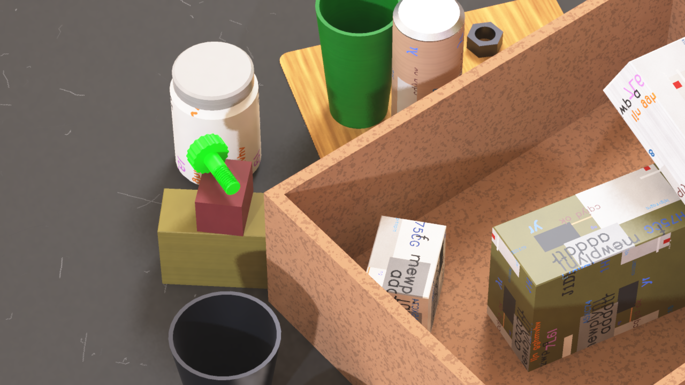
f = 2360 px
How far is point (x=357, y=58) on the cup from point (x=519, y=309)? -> Around 0.25 m.
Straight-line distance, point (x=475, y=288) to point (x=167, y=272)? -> Around 0.23 m.
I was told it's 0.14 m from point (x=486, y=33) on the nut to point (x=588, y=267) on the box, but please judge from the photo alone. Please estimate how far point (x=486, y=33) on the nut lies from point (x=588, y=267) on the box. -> Around 0.34 m.
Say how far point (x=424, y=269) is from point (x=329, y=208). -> Around 0.08 m.
